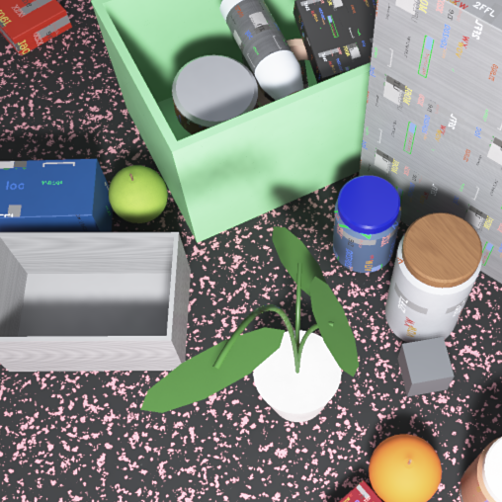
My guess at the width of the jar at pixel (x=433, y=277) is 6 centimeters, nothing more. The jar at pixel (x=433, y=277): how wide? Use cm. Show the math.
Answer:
Distance ≈ 69.9 cm
Opposite edges: (393, 270), (471, 287)
Span in the image = √((471 − 393)² + (287 − 270)²) = 80 px
Focal length ≈ 780 px
Actual span = distance × span in the image / focal length = 69.9 × 80 / 780 = 7.2 cm
